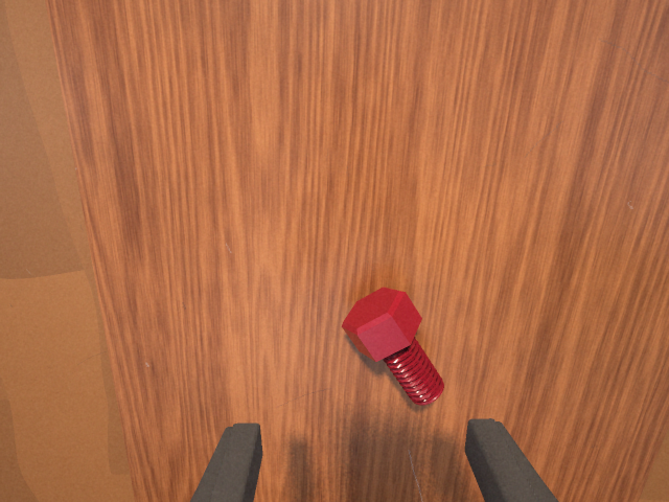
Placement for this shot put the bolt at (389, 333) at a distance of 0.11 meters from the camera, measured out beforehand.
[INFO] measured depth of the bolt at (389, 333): 0.11 meters
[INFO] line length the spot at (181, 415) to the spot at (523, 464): 0.124 meters
